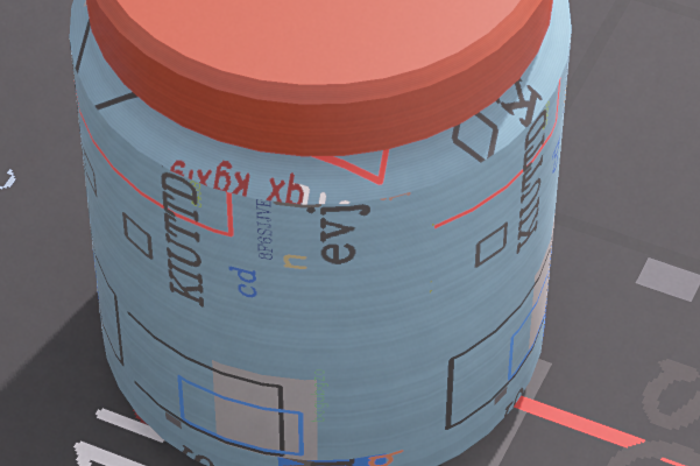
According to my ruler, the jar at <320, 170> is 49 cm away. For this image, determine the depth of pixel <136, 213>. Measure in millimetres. It's 515 millimetres away.
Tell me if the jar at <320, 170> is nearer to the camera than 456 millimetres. Nope
